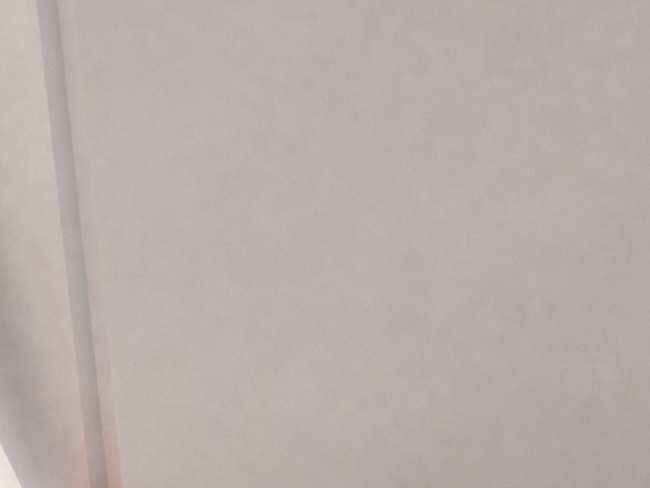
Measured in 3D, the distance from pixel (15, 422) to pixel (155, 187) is 6.2 inches.
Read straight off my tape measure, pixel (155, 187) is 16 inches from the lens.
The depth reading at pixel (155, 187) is 16 inches.
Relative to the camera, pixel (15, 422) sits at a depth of 21.1 inches.
